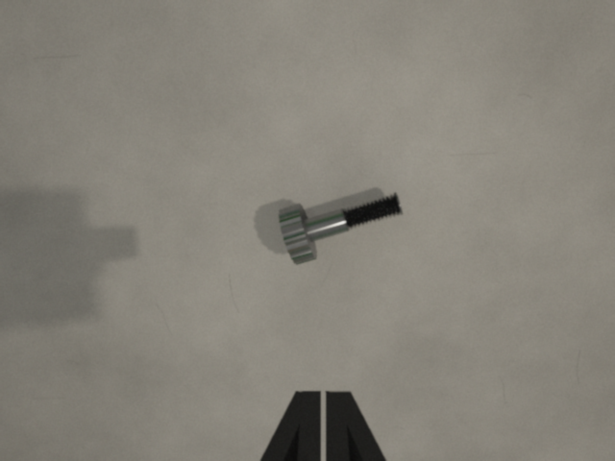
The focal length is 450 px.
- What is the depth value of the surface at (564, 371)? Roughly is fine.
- The surface at (564, 371) sits 22 centimetres from the camera.
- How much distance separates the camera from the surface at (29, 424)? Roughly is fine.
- The distance between the lens and the surface at (29, 424) is 24 centimetres.
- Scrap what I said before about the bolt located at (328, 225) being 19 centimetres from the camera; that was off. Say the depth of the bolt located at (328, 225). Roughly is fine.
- Seen from the camera, the bolt located at (328, 225) lies at a depth of 18 centimetres.
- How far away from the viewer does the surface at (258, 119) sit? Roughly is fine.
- The surface at (258, 119) is at a depth of 18 centimetres.
